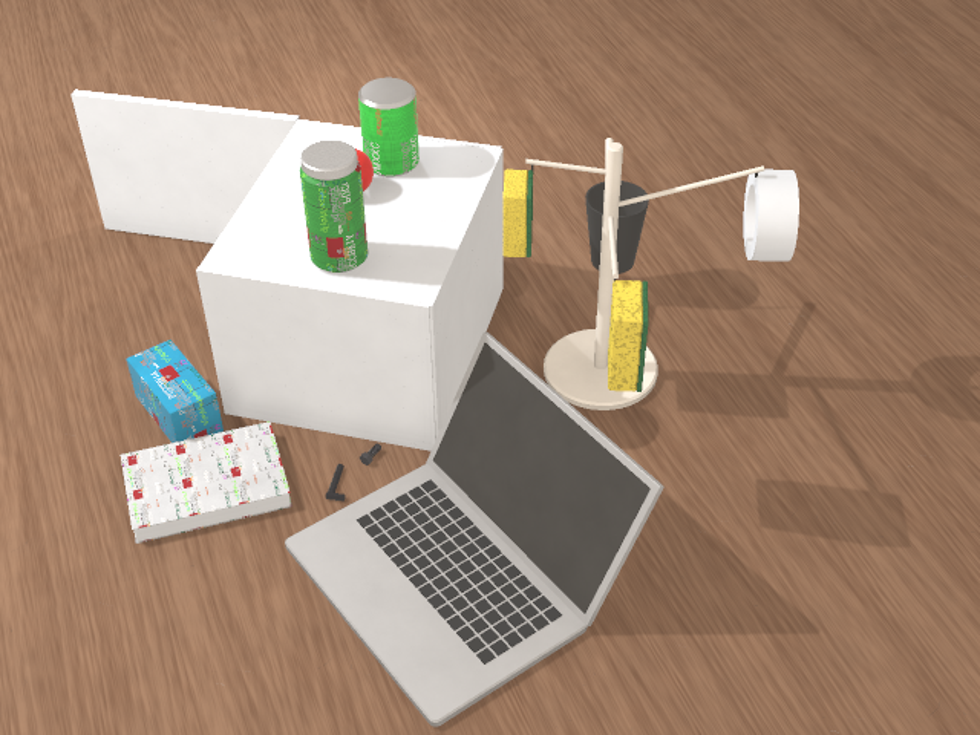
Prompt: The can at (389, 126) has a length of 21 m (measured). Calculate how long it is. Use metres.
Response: That 21 m doesn't fit this picture. I'd estimate 0.12 m.

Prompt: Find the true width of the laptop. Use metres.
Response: Roughly 0.35 m.

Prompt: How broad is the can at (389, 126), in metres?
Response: Roughly 0.07 m.

